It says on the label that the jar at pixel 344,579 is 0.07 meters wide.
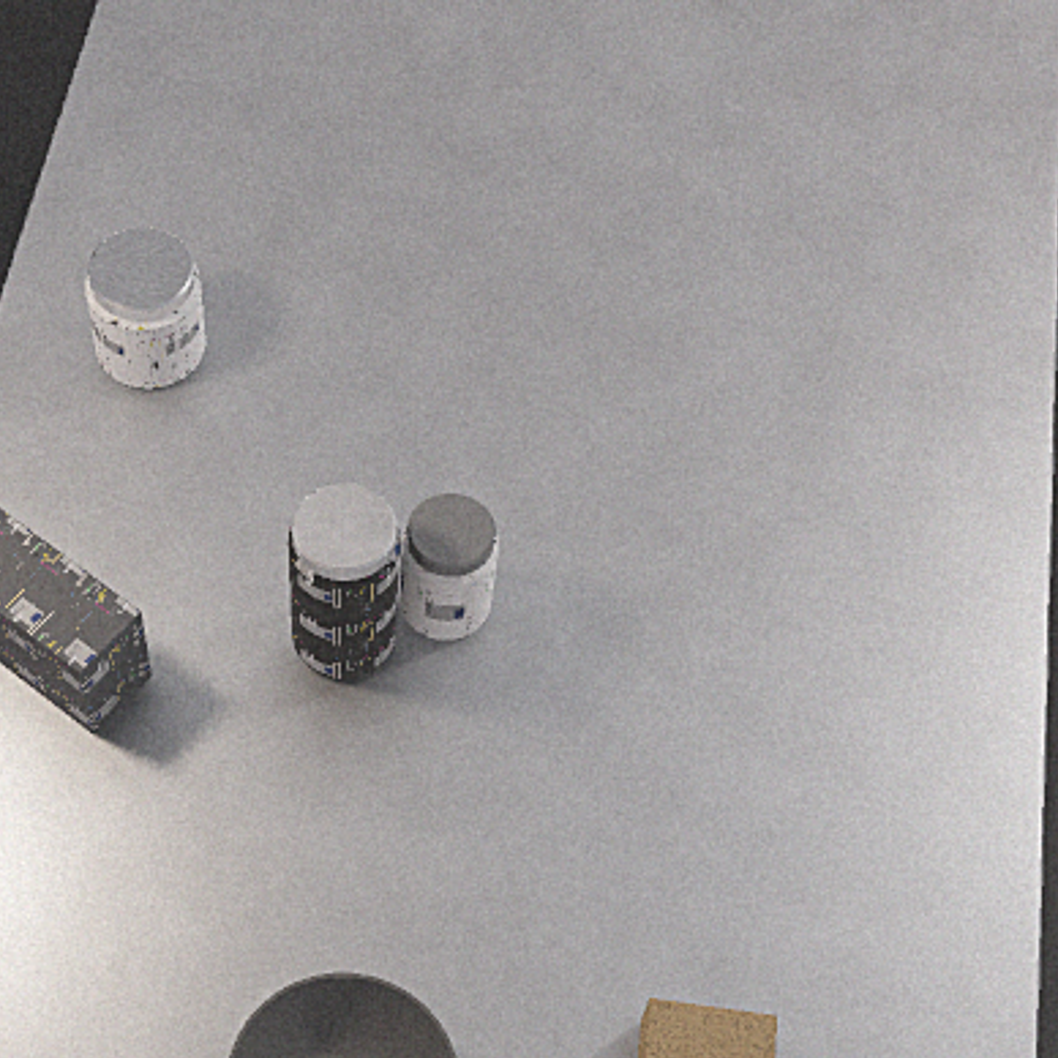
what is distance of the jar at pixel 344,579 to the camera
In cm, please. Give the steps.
True size = 7.0 cm (from the question)
Edge pixels: (290, 580), (396, 580)
Size in the image = 396 - 290 = 106 px
Focal length ≈ 2090 px
Depth = focal length × true size / size in the image = 2090 × 7.0 / 106 = 138.0 cm
